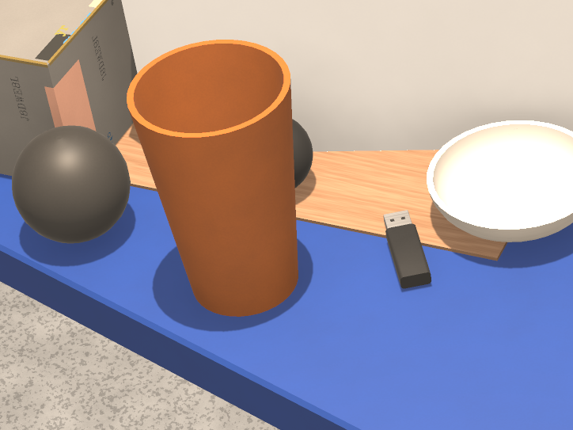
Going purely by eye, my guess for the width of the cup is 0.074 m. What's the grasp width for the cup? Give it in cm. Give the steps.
Distance from the camera ≈ 83.8 cm
Endpoints: (153, 181), (293, 175)
Size in the image = sqrt((293 - 153)^2 + (181 - 175)^2) = 140 px
Focal length ≈ 1910 px
Actual size = distance from the camera * size in the image / focal length = 83.8 * 140 / 1910 = 6.1 cm
